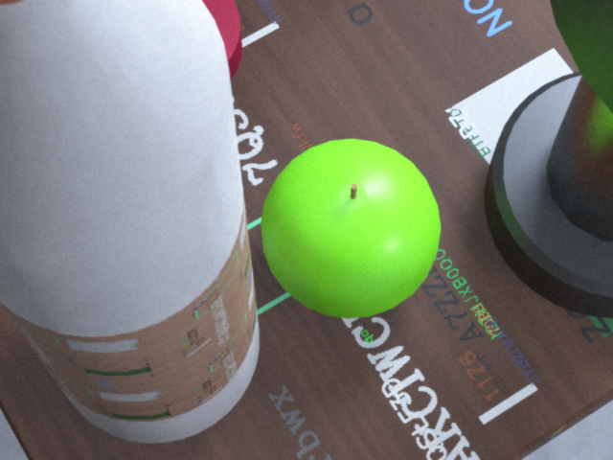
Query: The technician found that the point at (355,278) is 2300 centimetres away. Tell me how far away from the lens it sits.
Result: It looks closer to 48.9 centimetres, so I'd double-check that 2300 centimetres.
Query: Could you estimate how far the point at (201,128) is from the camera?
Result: 31.1 centimetres
